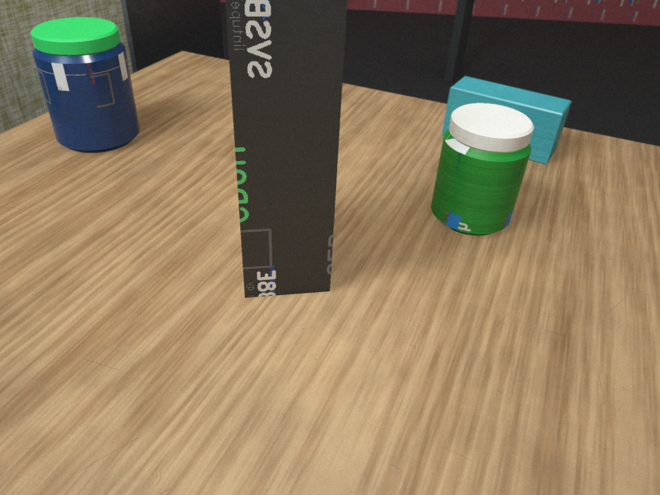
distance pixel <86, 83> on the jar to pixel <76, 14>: 0.332 meters
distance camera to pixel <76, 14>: 0.76 meters
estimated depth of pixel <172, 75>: 0.735 meters
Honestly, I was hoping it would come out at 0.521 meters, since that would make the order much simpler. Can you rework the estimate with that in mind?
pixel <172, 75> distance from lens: 0.735 meters
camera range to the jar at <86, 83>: 0.507 meters
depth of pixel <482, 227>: 0.455 meters
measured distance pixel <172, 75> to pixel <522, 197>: 0.486 meters
